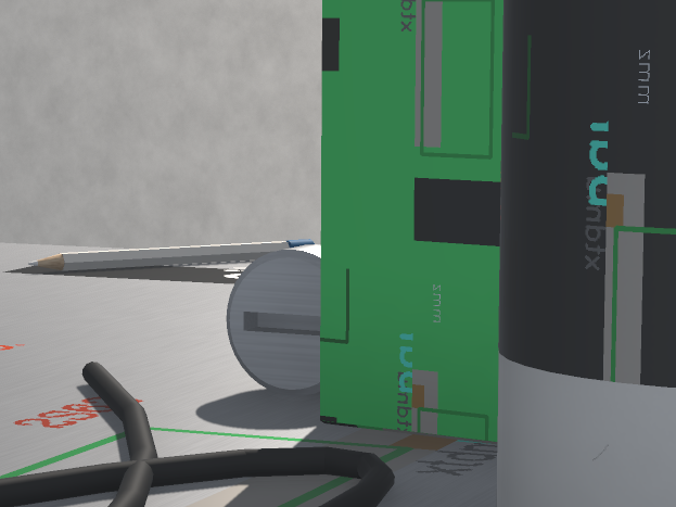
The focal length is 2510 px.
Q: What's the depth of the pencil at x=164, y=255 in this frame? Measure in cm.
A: 95.4
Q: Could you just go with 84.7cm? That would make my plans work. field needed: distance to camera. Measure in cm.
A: 95.4
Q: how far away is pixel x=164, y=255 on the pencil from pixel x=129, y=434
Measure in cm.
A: 39.5
